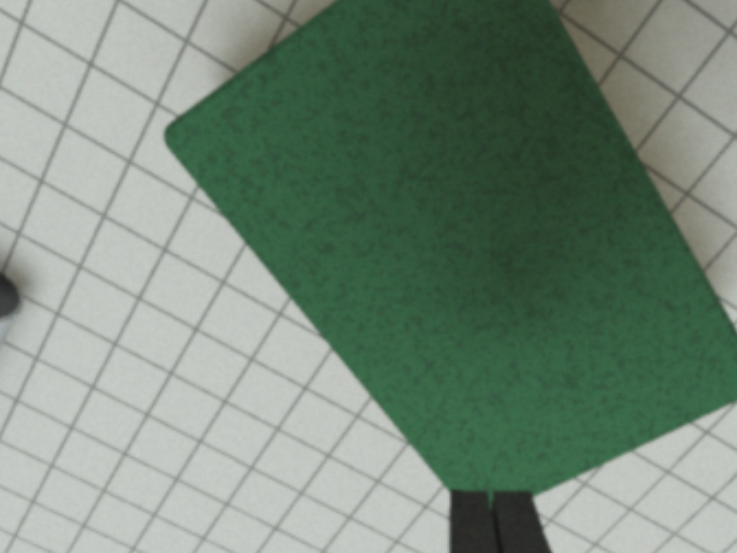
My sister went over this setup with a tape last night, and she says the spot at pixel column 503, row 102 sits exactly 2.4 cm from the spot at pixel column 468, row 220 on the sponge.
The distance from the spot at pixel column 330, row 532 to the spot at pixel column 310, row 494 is 1.5 cm.
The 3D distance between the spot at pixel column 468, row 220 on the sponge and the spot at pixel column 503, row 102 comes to 2.4 cm.
